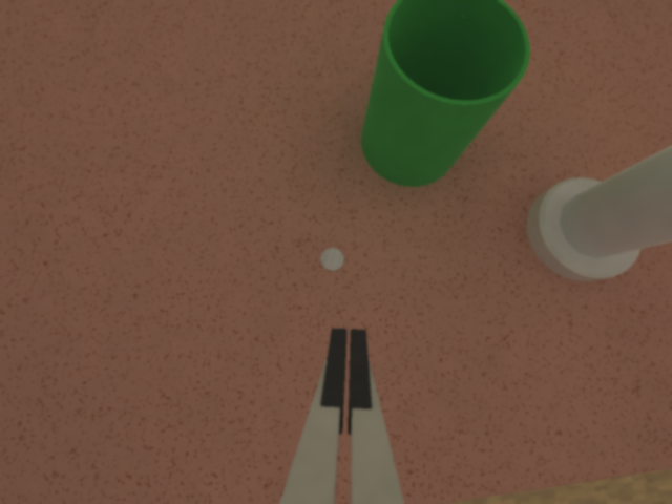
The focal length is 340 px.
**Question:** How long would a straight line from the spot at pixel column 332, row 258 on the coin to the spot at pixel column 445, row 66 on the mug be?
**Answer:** 7.2 inches

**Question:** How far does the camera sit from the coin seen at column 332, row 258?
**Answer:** 11.3 inches

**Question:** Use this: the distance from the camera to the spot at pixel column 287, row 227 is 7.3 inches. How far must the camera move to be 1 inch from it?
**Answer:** 6.3 inches

